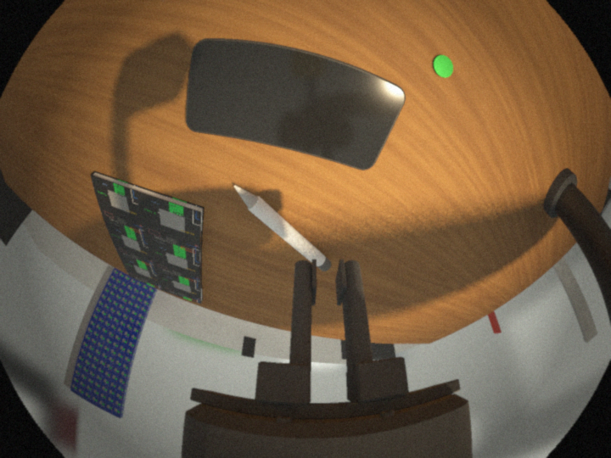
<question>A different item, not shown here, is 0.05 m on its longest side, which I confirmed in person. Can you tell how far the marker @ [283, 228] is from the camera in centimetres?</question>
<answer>19.5 cm.</answer>
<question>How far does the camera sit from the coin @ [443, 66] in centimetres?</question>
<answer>9.4 cm.</answer>
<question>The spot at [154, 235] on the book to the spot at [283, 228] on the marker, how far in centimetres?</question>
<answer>17.3 cm.</answer>
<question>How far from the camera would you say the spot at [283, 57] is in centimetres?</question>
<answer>9.8 cm.</answer>
